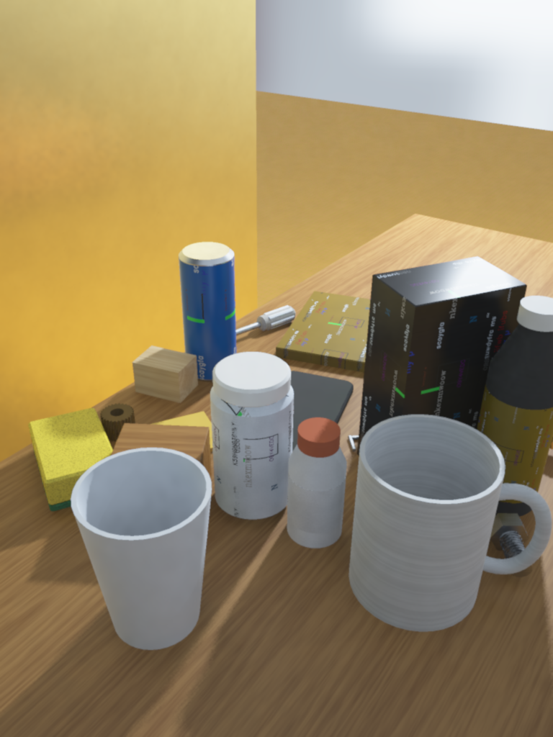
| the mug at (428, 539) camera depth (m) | 0.416 |
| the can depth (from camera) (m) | 0.669 |
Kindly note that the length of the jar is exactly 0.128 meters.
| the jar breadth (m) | 0.058 |
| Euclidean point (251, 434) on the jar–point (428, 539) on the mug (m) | 0.145 |
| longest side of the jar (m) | 0.128 |
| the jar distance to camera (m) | 0.495 |
